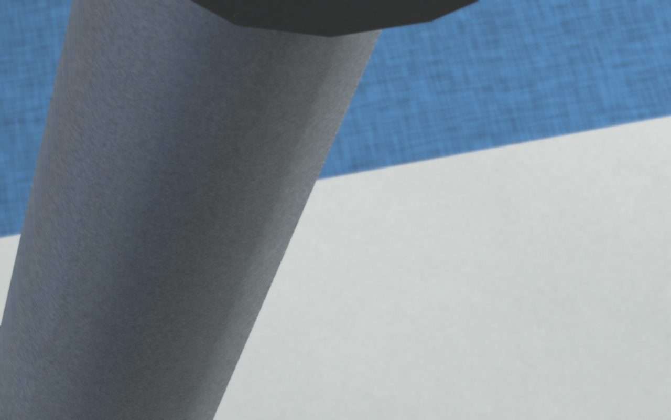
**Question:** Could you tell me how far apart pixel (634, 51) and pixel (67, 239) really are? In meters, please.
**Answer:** I get 1.631 m.

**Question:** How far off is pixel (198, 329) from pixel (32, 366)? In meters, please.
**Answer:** Estimated: 0.063 m.

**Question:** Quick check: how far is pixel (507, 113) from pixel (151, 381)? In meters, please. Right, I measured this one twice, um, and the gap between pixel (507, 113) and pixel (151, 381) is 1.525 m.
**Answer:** The answer is 1.525 m.

